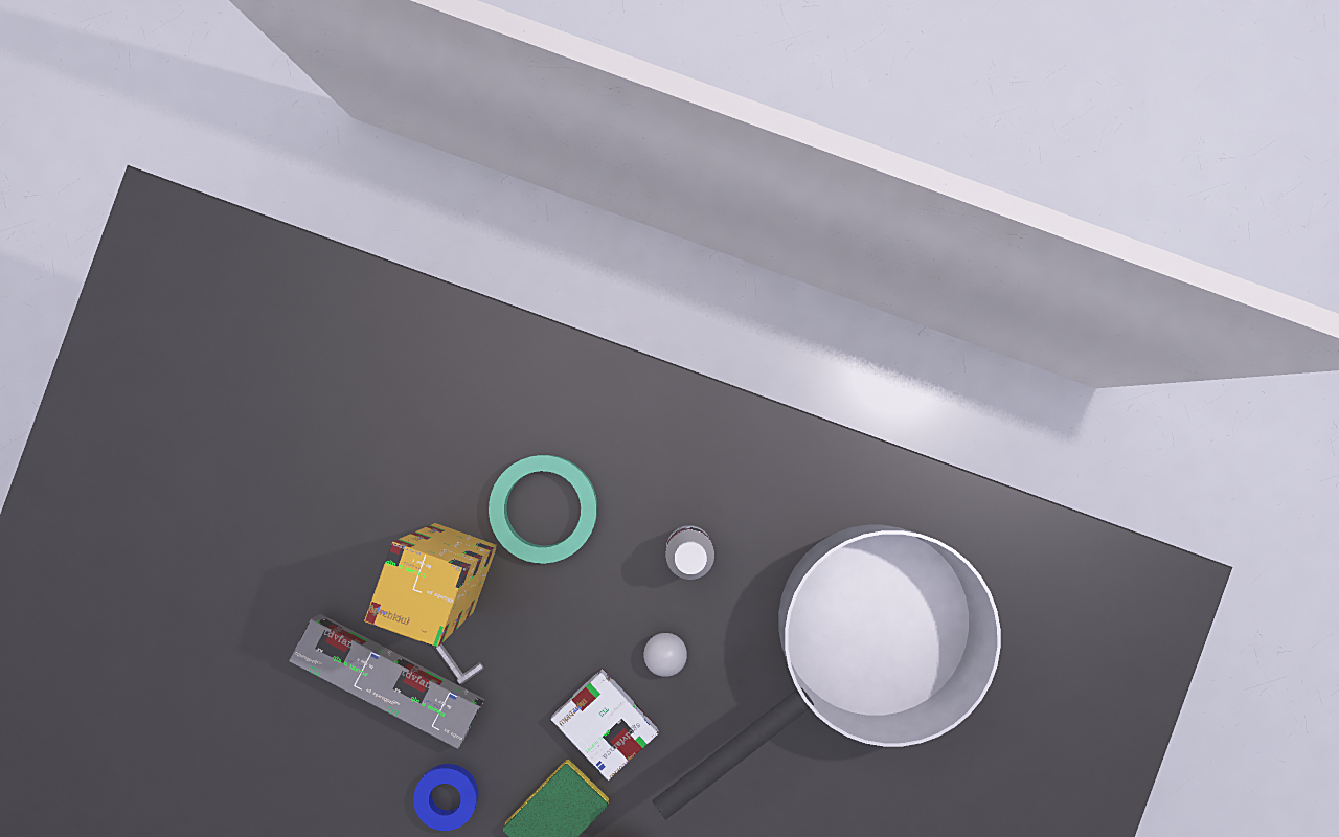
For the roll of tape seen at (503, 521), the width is 0.11 metres.
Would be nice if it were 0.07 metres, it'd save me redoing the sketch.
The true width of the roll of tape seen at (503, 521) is 0.11 metres.
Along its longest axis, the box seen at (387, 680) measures 0.19 metres.
